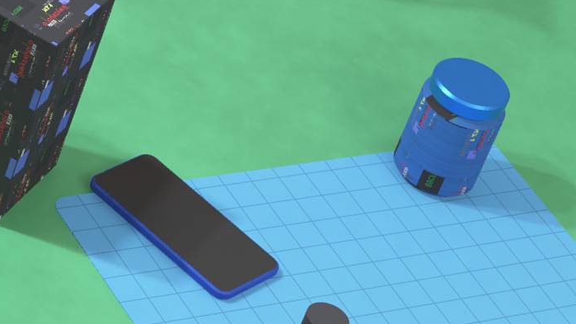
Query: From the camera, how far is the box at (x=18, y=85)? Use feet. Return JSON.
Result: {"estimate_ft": 7.8}
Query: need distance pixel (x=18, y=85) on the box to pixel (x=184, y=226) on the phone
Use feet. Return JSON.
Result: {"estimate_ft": 0.7}
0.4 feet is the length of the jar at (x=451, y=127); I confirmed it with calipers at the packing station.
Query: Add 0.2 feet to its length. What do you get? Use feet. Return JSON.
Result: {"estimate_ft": 0.6}
